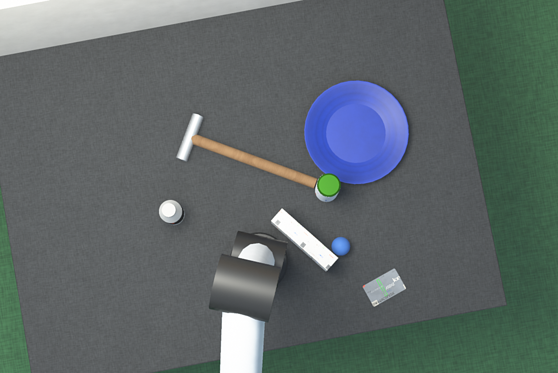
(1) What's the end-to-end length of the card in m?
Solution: around 0.08 metres
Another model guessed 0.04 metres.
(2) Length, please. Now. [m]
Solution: around 0.08 metres
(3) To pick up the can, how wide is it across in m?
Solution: around 0.05 metres
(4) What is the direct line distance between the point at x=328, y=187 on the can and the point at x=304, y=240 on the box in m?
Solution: around 0.13 metres
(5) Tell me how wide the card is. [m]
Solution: around 0.05 metres
